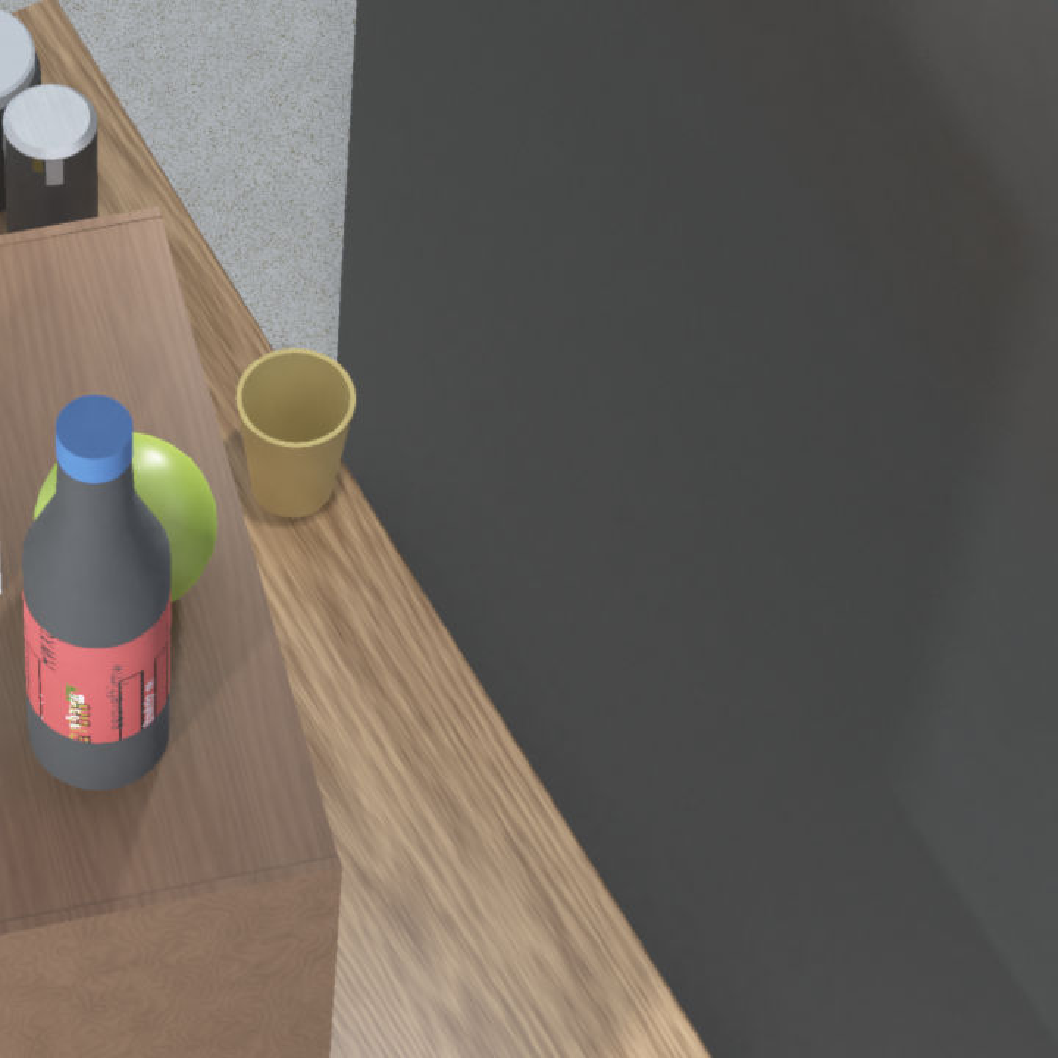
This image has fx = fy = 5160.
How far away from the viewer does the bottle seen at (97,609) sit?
6.7 ft
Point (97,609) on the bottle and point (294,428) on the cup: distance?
2.9 ft
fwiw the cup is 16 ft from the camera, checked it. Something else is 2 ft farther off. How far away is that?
18 ft
